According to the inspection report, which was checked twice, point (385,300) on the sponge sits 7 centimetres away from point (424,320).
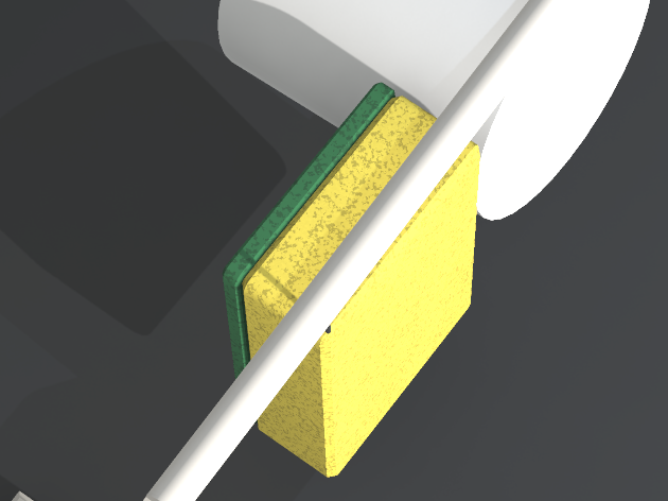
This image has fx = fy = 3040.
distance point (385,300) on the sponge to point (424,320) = 7 centimetres
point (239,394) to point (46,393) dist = 25.2 centimetres
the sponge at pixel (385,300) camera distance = 105.9 centimetres
